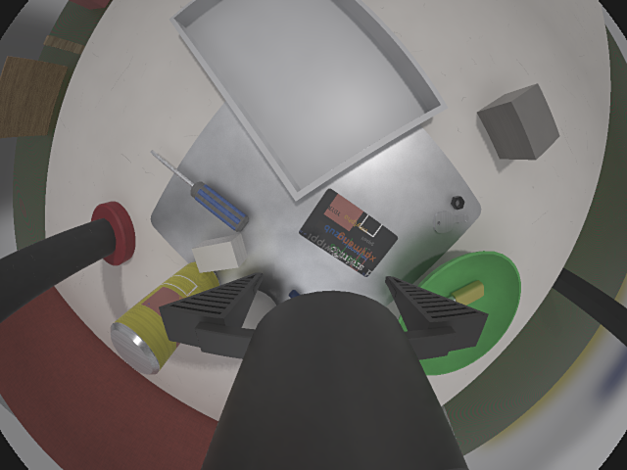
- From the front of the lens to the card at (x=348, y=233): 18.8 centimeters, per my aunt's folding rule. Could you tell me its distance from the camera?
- 18.8 centimeters
